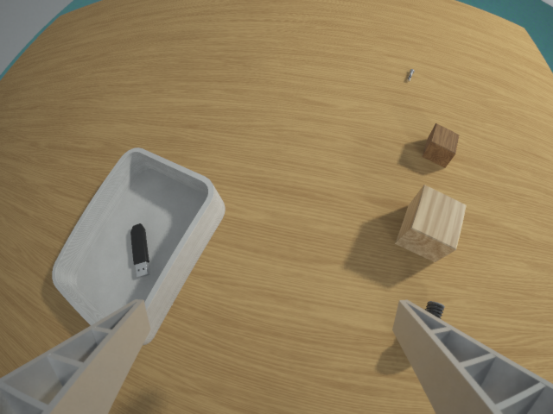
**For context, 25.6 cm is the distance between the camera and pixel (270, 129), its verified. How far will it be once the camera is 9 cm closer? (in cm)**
16.6

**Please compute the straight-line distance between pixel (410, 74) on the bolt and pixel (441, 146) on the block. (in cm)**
11.9

